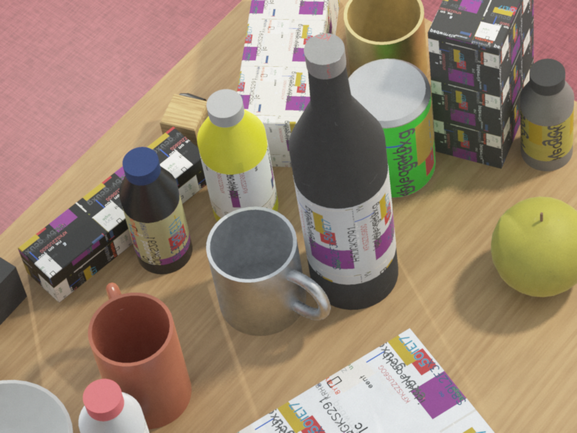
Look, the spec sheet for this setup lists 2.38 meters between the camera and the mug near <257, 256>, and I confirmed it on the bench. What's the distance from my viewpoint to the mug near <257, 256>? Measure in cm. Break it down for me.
Depth = 238.0 cm, as given
So the depth is 238.0 cm.
